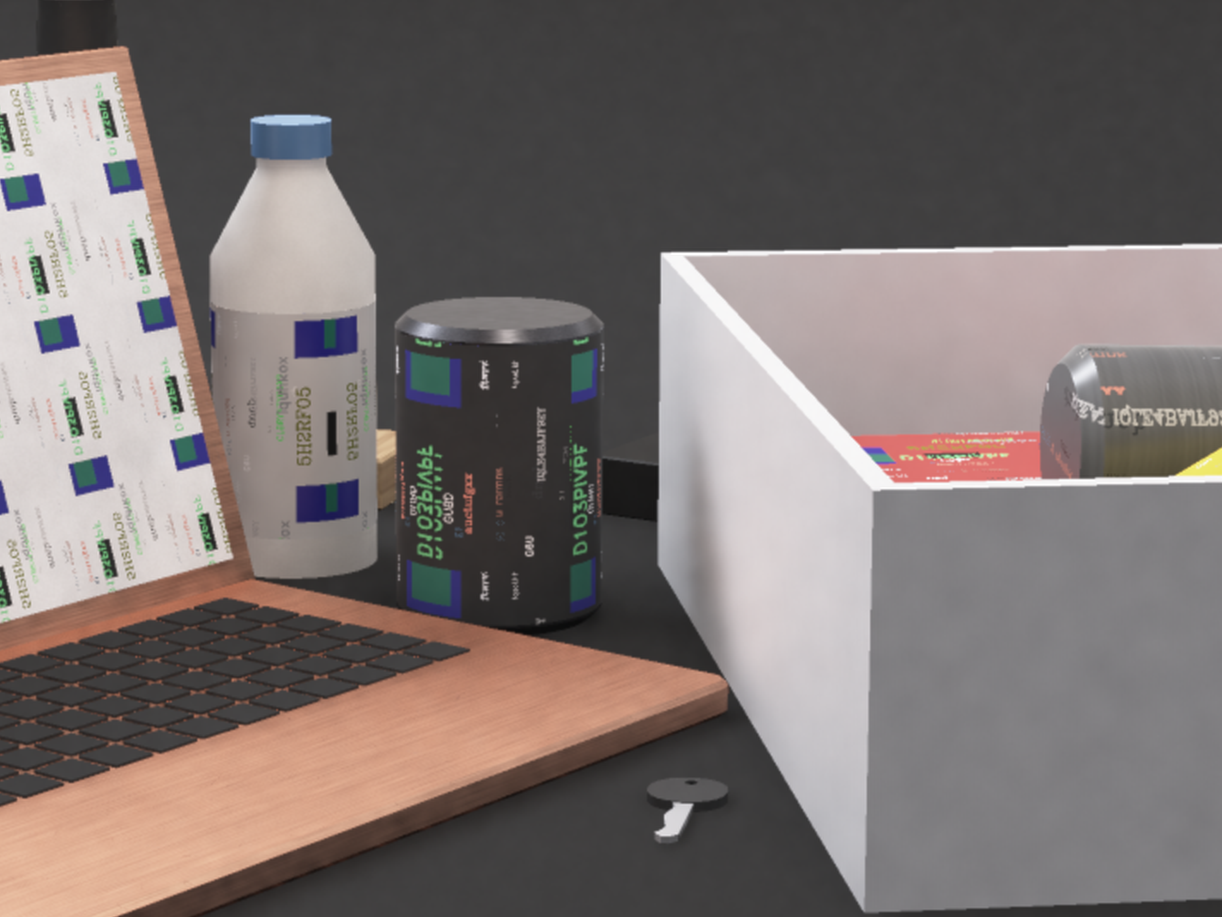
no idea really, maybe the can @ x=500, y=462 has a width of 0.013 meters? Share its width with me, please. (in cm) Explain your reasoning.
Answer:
Distance from the camera ≈ 131.8 cm
Opposite edges: (397, 466), (601, 466)
Span in pixels = 601 − 397 = 204 px
Focal length ≈ 3730 px
Real span = distance from the camera × span in pixels ÷ focal length = 131.8 × 204 ÷ 3730 = 7.2 cm
